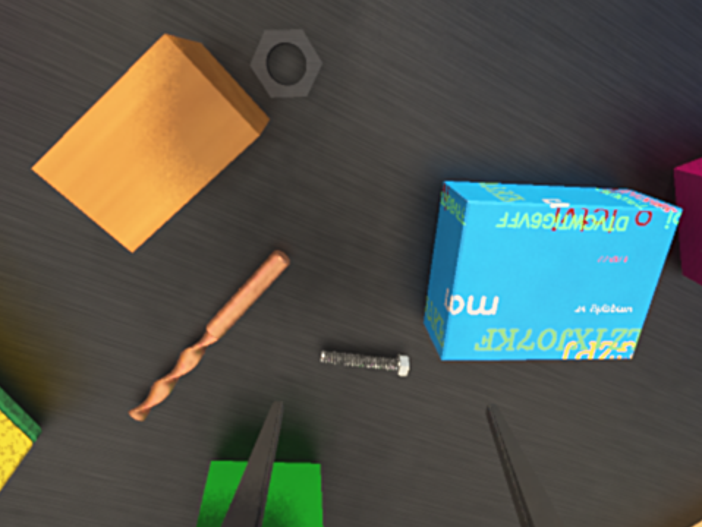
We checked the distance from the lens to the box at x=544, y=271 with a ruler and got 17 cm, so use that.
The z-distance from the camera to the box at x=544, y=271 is 17 cm.
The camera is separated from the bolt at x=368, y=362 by 20.8 cm.
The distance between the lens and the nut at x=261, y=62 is 14.9 cm.
